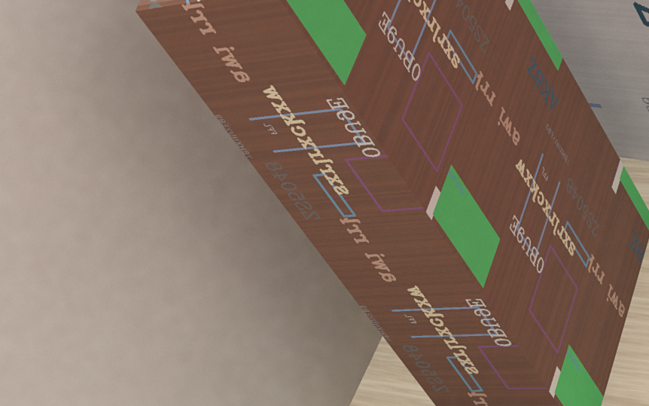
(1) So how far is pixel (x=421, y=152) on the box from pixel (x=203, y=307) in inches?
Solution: 3.9
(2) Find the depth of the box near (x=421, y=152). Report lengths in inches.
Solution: 17.5
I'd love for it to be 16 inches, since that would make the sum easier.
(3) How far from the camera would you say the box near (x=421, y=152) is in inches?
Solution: 17.5
